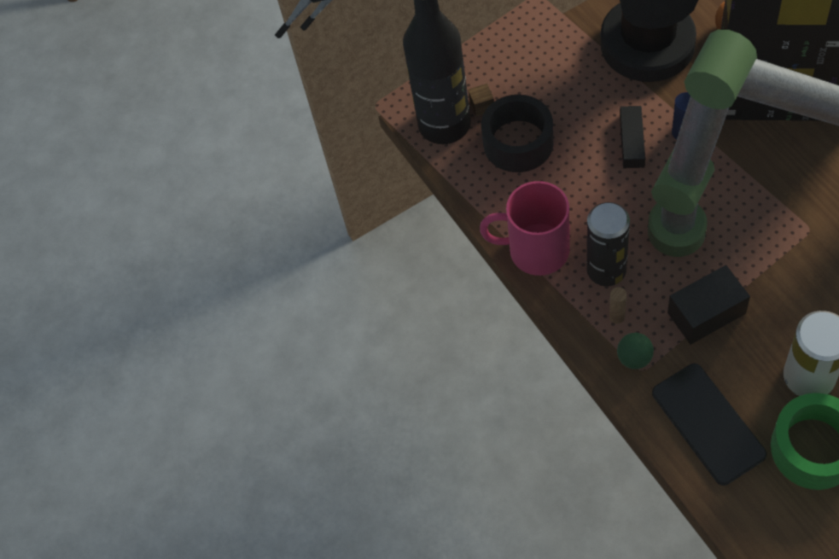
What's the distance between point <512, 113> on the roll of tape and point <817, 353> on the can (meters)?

0.57

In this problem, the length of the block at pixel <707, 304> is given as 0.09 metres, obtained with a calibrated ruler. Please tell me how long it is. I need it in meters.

0.09

